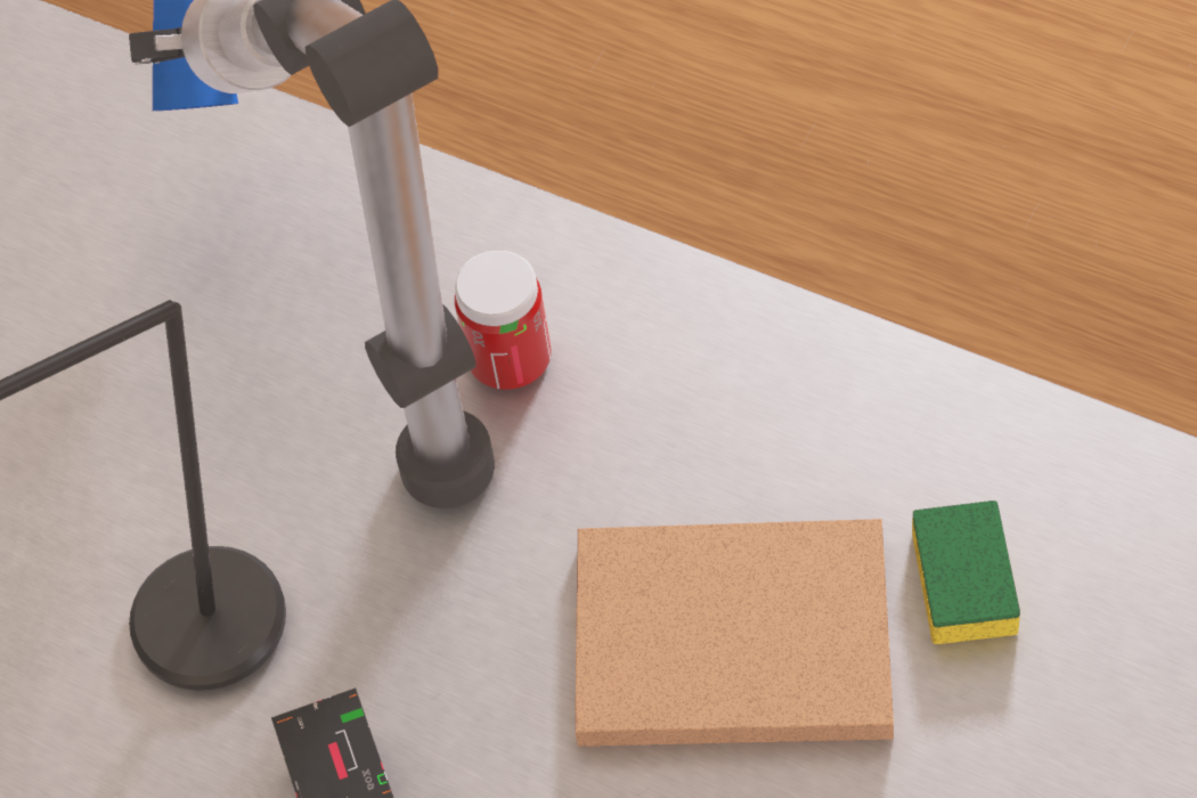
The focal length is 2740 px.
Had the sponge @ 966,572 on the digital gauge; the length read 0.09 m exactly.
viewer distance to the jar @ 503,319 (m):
1.84
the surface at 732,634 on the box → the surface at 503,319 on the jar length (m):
0.26
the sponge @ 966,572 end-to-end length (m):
0.09
